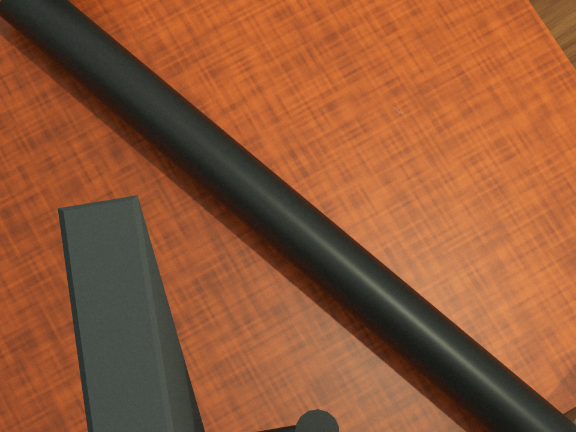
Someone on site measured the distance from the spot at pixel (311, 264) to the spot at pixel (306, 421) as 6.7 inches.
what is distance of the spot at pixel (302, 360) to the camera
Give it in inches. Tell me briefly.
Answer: 17 inches.
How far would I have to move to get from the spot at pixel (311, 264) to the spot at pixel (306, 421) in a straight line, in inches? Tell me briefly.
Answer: Straight line: 6.7 inches.
